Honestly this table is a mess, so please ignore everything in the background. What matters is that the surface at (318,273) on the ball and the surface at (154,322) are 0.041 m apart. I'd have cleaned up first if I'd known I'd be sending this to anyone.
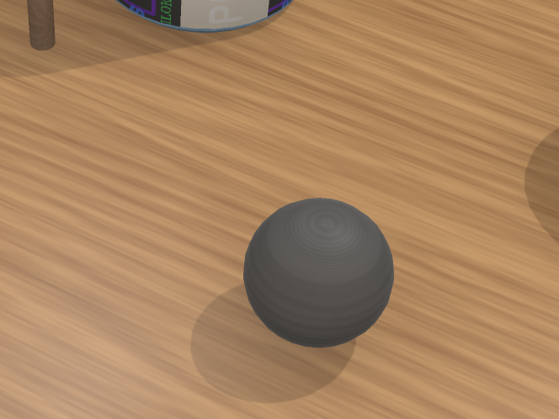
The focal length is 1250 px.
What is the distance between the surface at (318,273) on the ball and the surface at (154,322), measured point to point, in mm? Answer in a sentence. A string stretched from the surface at (318,273) on the ball to the surface at (154,322) would measure 41 millimeters.
